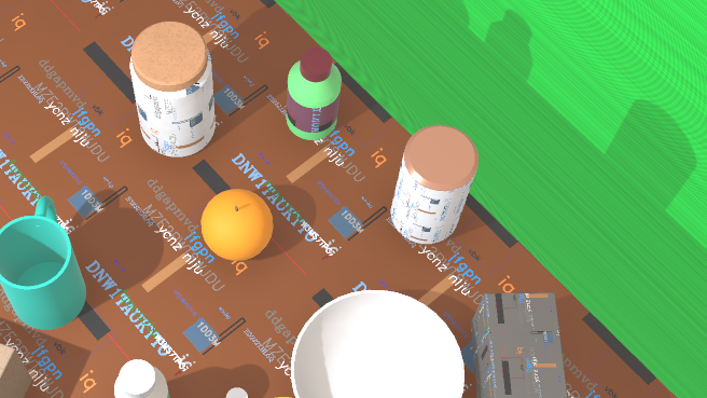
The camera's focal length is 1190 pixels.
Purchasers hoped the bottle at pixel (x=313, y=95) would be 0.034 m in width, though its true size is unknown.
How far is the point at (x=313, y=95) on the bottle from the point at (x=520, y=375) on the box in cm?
Somewhere around 32.5 cm.
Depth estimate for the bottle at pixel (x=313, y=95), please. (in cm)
Approximately 112.4 cm.
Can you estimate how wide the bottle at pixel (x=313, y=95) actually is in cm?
I'd say 4.8 cm.
